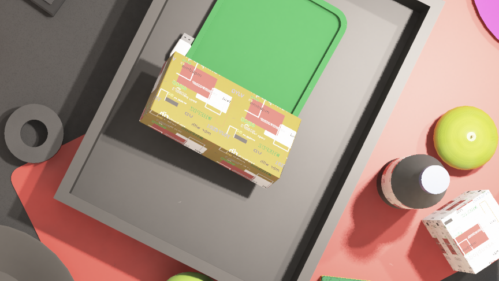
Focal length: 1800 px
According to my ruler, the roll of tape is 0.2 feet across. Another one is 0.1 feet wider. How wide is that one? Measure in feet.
That comes to 0.3 feet.
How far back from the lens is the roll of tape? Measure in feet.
The distance between the lens and the roll of tape is 6.1 feet.
